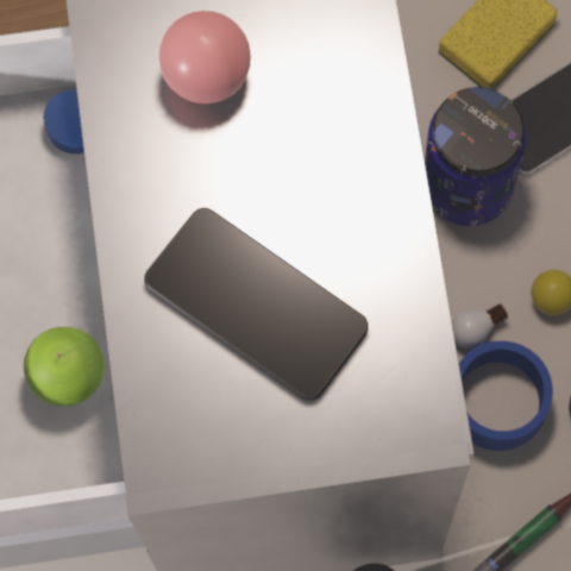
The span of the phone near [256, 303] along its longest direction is 15 cm.
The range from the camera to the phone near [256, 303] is 137 cm.
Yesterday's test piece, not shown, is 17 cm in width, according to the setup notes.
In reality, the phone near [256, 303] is 7 cm wide.
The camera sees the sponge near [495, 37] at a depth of 188 cm.
